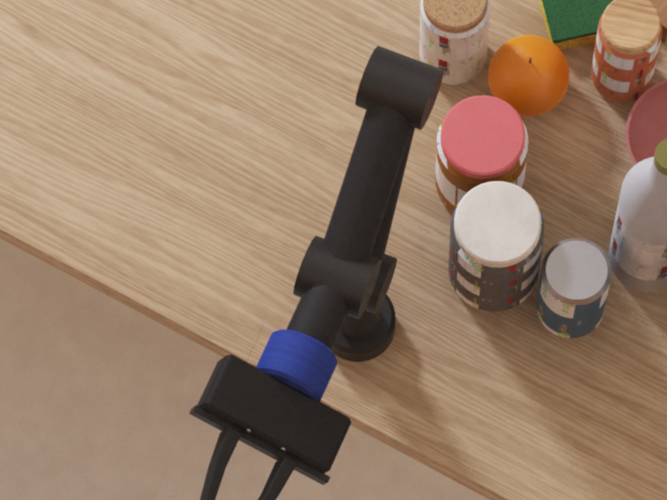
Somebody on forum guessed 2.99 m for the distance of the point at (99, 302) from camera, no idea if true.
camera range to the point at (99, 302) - 3.8 m
